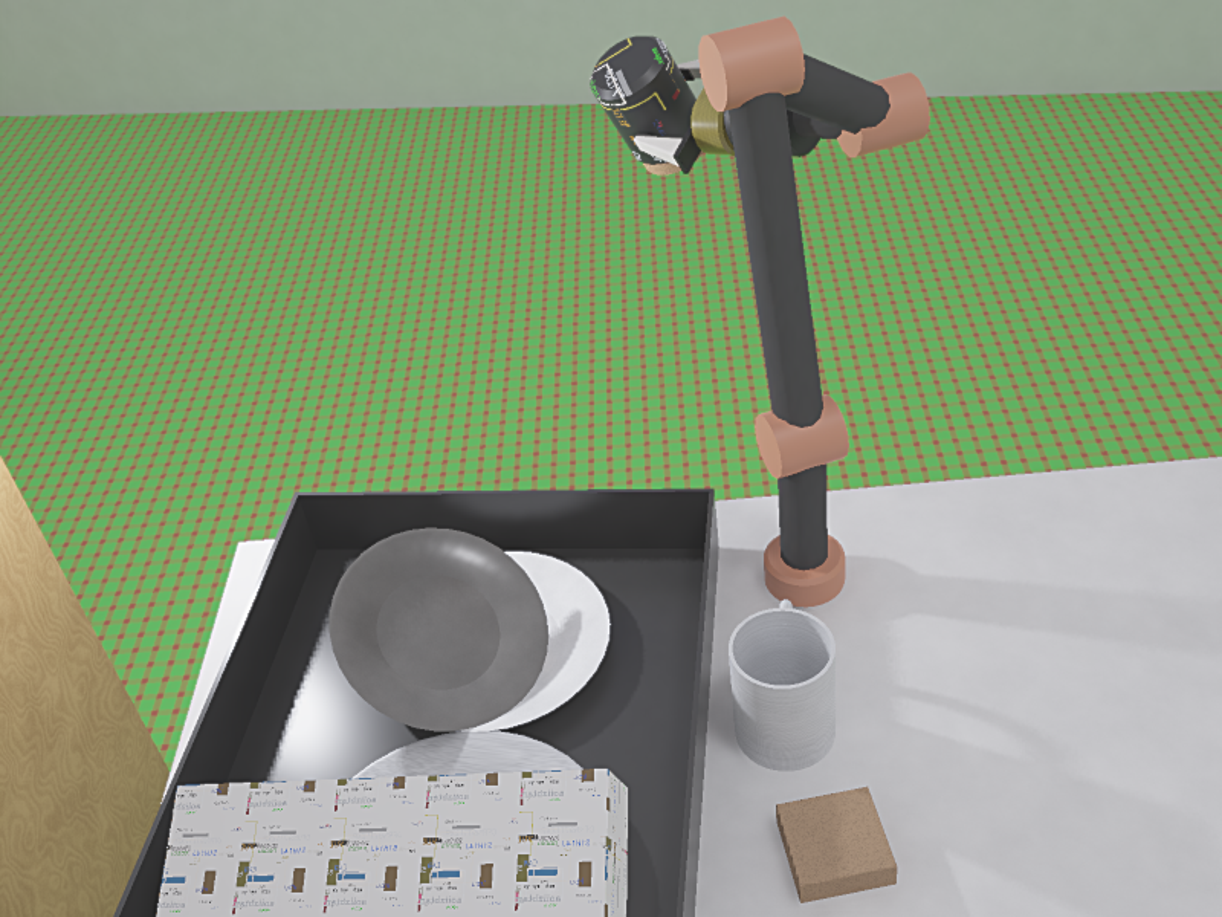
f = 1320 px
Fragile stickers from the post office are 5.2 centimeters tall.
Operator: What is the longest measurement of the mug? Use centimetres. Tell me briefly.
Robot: It's 13.3 cm long.
